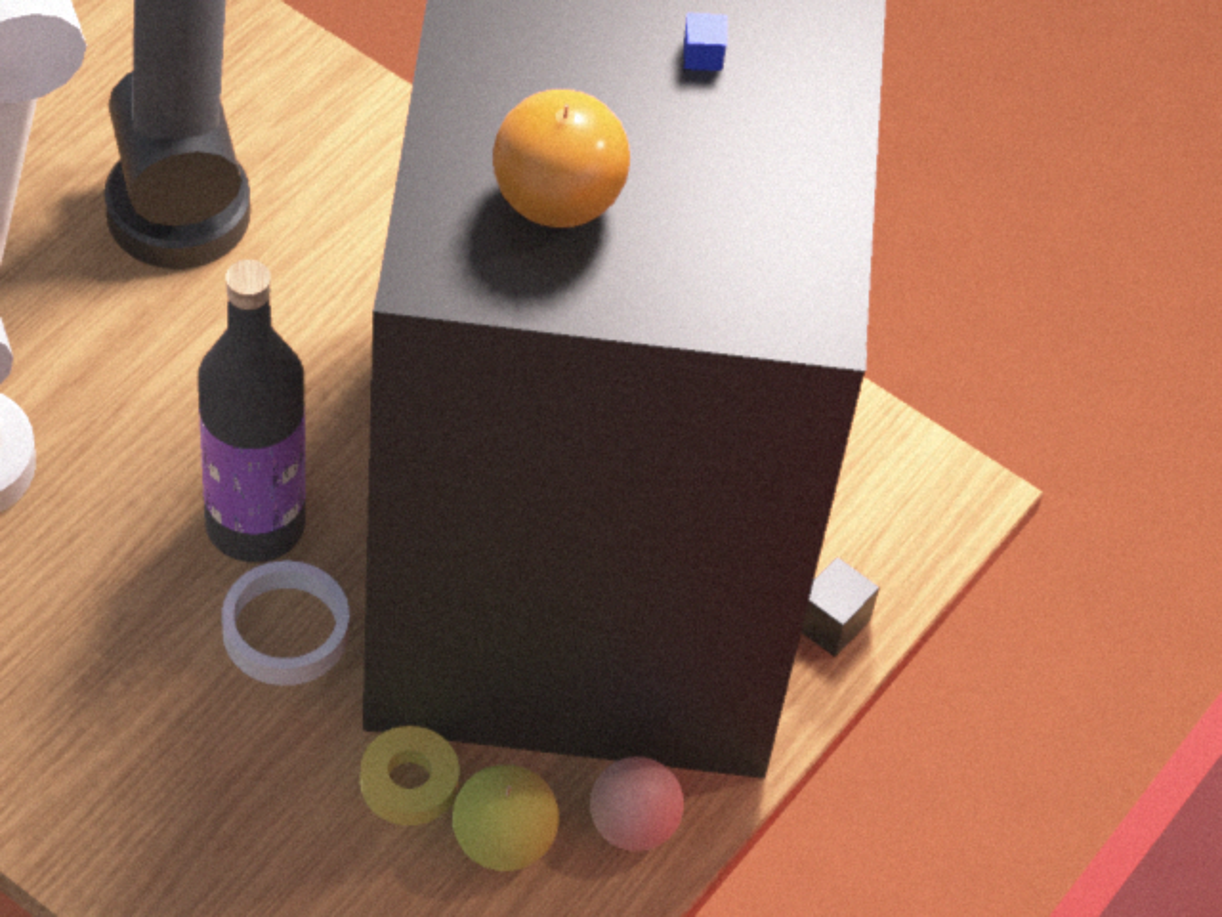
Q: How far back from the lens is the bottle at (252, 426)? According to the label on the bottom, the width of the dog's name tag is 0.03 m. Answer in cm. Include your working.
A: Real size ≈ 7.4 cm
Endpoints: (199, 411), (304, 411)
Size in the image = 304 − 199 = 105 px
Focal length ≈ 3110 px
Distance = focal length × real size / size in the image = 3110 × 7.4 / 105 = 219.2 cm
